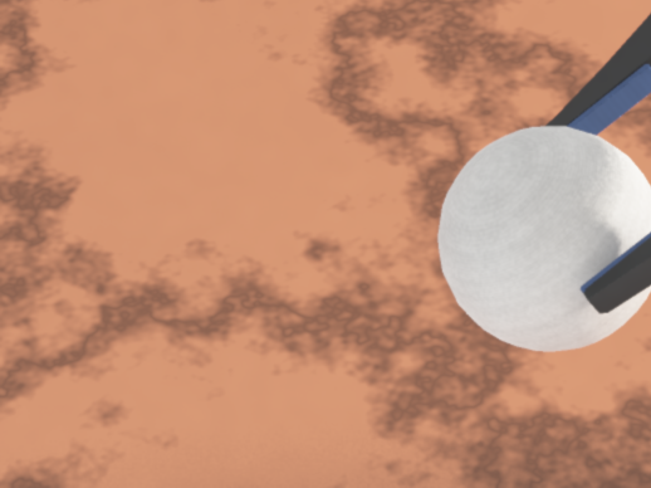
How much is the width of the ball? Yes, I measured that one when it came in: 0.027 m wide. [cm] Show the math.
Real size = 2.7 cm (as stated)
Answer: 2.7 cm
